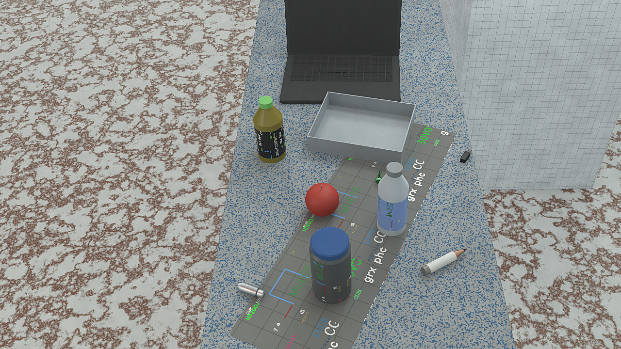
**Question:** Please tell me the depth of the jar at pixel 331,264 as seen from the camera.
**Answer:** about 108.9 centimetres

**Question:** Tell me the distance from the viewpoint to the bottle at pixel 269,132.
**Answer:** about 139.2 centimetres

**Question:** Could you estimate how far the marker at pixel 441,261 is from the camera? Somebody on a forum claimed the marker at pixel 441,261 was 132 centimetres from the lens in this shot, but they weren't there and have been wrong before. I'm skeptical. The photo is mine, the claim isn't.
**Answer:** about 121.3 centimetres

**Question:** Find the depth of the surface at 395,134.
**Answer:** about 149.9 centimetres

